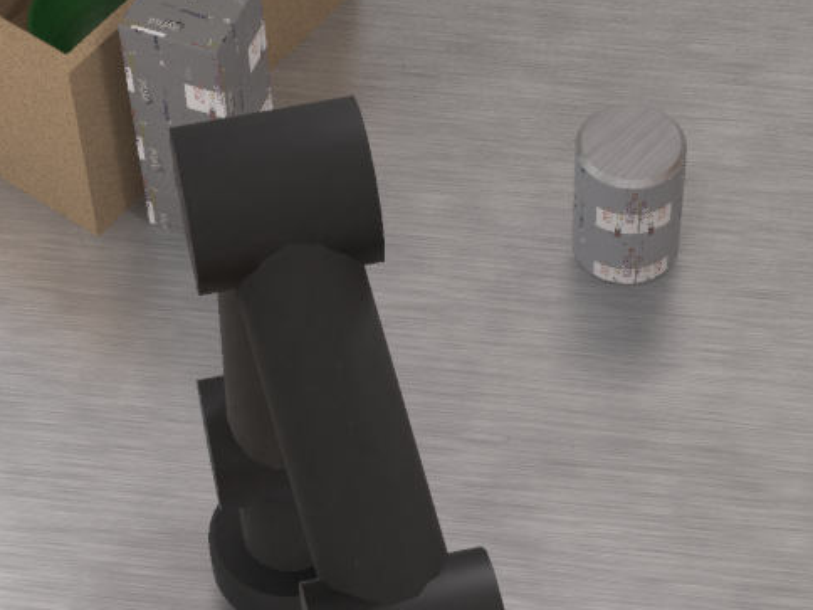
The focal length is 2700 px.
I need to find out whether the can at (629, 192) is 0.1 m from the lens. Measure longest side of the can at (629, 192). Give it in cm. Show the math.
Depth: about 181.9 cm
Edges: (625, 283), (632, 105)
Apparent size = sqrt((632 - 625)^2 + (283 - 105)^2) = 178 px
True size = depth * apparent size / focal length = 181.9 * 178 / 2700 = 12.0 cm
